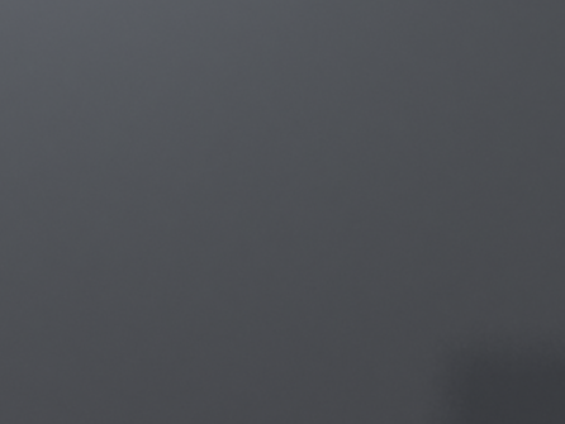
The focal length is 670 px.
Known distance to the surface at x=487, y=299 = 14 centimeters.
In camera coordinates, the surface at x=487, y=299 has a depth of 14 centimeters.
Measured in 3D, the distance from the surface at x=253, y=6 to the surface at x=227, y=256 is 5 centimeters.
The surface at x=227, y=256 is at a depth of 14 centimeters.
